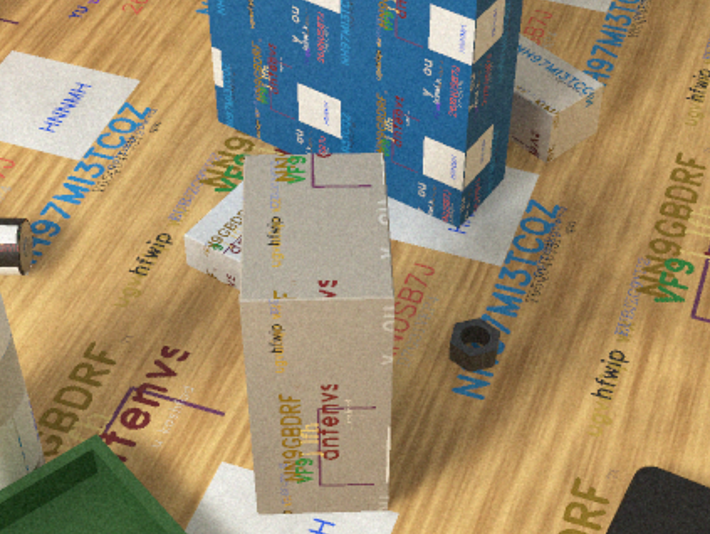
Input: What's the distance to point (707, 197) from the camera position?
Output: 866 millimeters.
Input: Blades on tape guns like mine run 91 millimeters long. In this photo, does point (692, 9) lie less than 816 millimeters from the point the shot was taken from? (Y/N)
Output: N.
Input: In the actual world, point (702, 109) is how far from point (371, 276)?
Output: 414 millimeters.
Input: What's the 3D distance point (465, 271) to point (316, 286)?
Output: 241 millimeters.
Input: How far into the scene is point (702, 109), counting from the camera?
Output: 928 millimeters.
